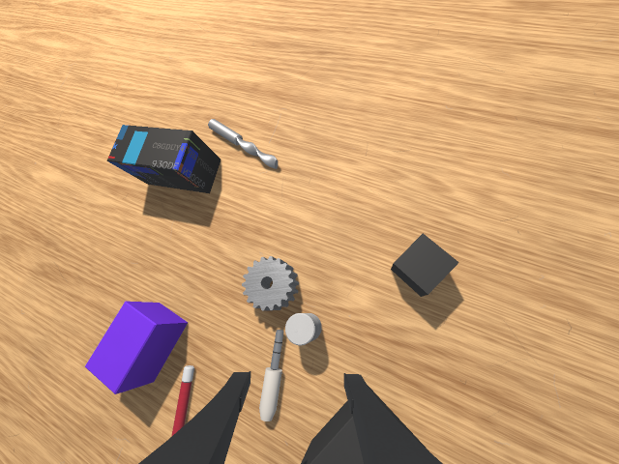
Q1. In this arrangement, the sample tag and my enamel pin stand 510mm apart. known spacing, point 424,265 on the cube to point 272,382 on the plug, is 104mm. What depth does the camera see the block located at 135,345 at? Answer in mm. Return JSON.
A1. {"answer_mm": 155}

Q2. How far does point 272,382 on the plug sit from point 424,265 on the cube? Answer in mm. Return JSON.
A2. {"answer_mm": 104}

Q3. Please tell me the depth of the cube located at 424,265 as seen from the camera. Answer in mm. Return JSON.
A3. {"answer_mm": 142}

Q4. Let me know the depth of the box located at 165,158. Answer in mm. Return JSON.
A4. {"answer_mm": 177}

